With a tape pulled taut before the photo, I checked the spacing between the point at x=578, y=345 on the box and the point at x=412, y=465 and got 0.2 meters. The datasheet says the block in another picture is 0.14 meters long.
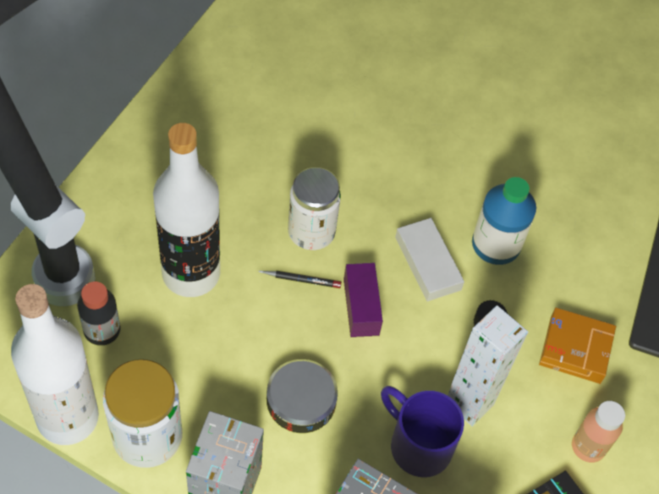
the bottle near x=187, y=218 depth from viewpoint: 1.03 meters.
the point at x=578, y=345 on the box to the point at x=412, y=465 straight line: 0.2 meters.
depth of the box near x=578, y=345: 1.13 meters.
